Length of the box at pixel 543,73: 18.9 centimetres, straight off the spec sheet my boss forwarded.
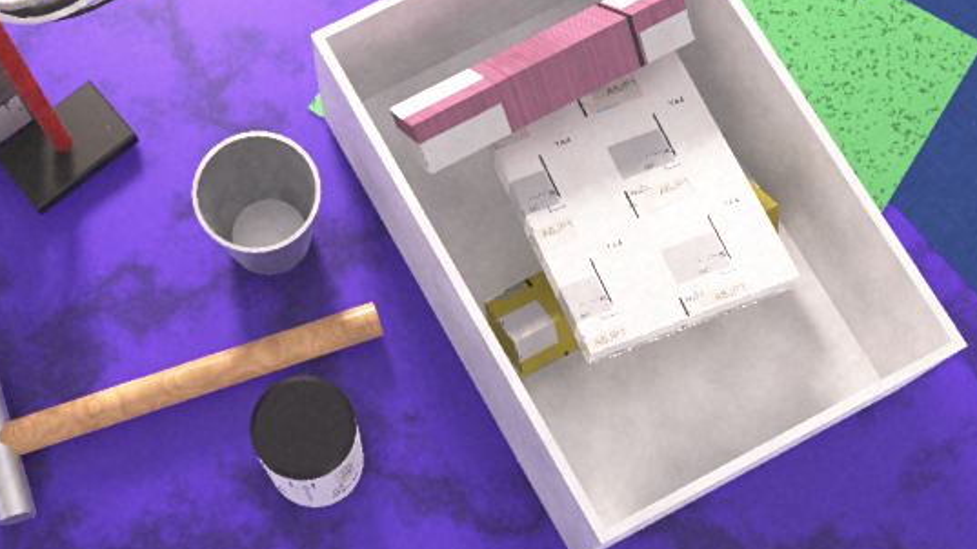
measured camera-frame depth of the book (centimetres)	79.1
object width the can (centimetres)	6
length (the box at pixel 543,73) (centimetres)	18.9
